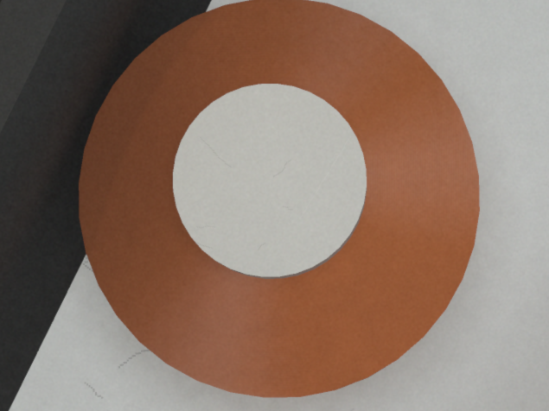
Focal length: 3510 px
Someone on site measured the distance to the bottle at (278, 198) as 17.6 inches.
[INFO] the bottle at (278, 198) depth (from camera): 17.6 inches
